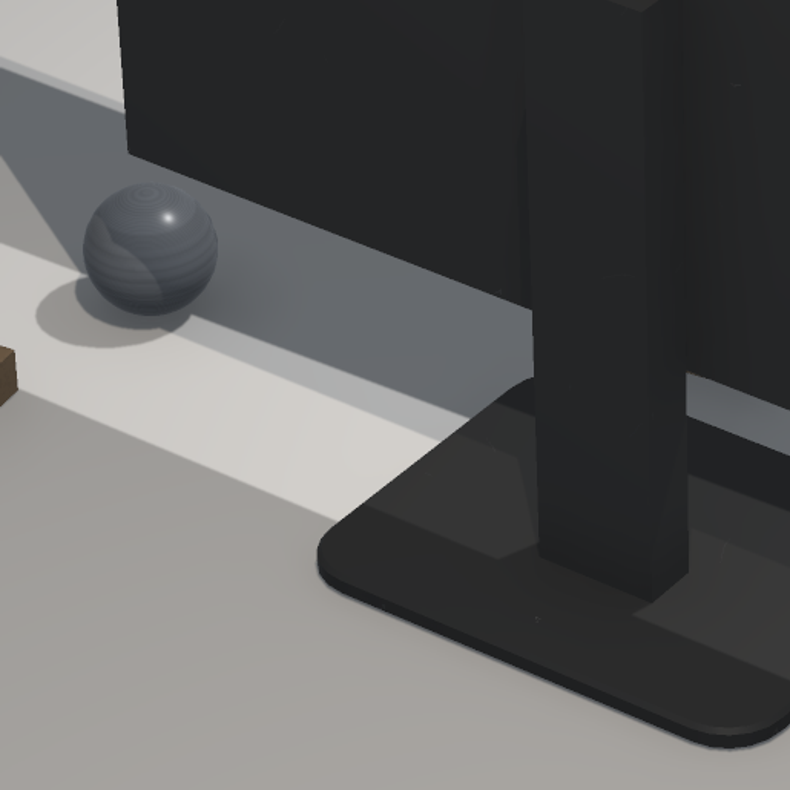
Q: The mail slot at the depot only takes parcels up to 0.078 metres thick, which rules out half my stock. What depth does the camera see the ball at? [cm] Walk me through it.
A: Real size ≈ 5.6 cm
Edges: (83, 249), (217, 249)
Apparent size = 217 − 83 = 134 px
Focal length ≈ 5720 px
Depth = focal length × real size ÷ apparent size = 5720 × 5.6 ÷ 134 = 239.0 cm
